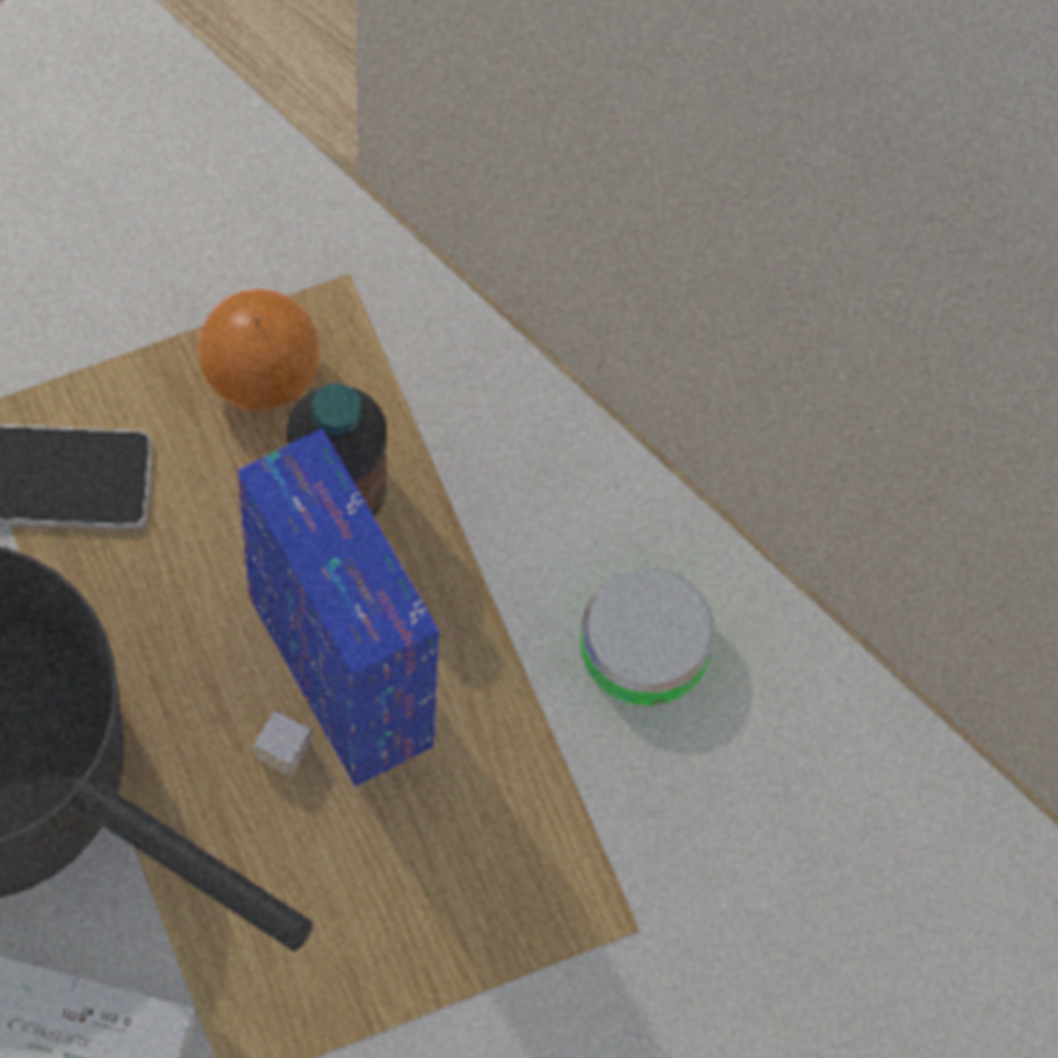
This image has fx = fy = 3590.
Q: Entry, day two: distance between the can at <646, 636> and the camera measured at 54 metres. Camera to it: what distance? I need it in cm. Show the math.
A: 54 metres can't be right, so I'll go by the picture.
Physical size ≈ 8.5 cm
Opposite edges: (580, 636), (714, 636)
Size in pixels = 714 - 580 = 134 px
Distance from the camera = focal length × physical size / size in pixels = 3590 × 8.5 / 134 = 227.7 cm
